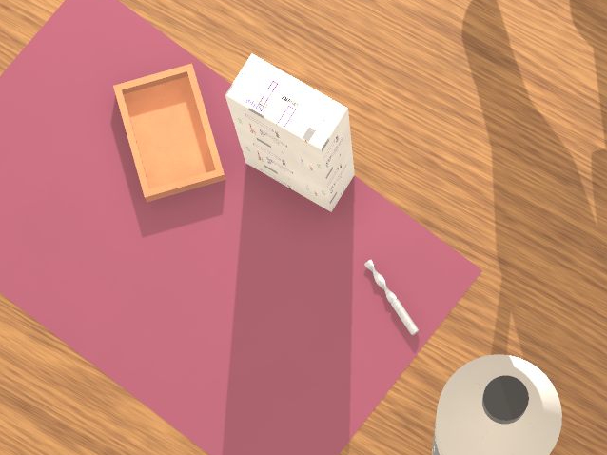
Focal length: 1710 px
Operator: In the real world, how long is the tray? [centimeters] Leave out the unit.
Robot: 10.9
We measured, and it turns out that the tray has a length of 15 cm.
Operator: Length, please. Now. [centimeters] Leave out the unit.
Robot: 15
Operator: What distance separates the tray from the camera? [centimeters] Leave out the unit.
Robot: 203.1
